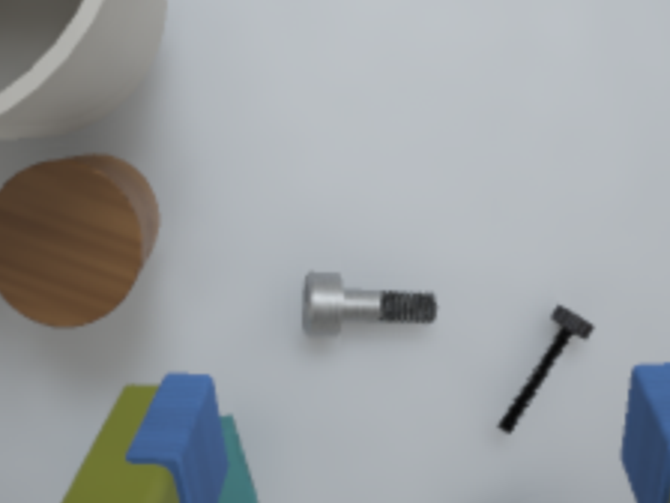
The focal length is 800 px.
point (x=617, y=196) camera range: 25.5 cm
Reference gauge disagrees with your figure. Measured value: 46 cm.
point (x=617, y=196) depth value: 46 cm
